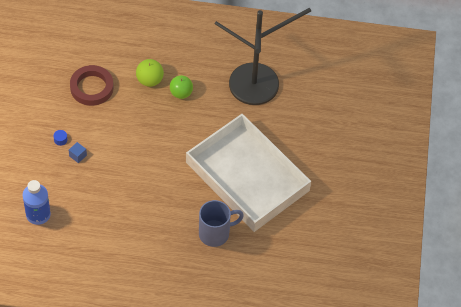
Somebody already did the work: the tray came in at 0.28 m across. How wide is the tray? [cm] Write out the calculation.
Actual size ≈ 28.0 cm (from the question)
Answer: 28.0 cm
